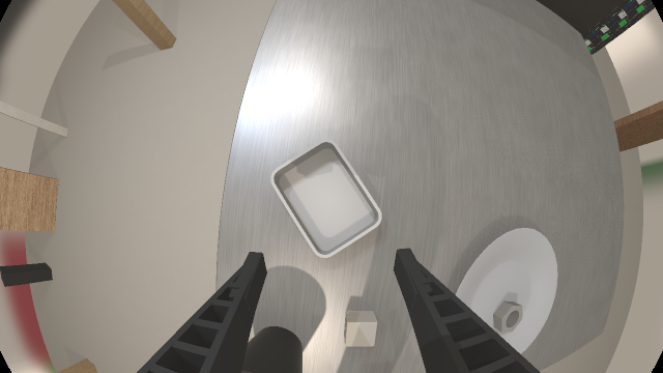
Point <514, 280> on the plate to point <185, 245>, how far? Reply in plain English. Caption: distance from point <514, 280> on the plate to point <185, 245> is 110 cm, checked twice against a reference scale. It comes to 110 cm.
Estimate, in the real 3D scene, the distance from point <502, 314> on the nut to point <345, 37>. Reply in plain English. I get 34.4 cm.
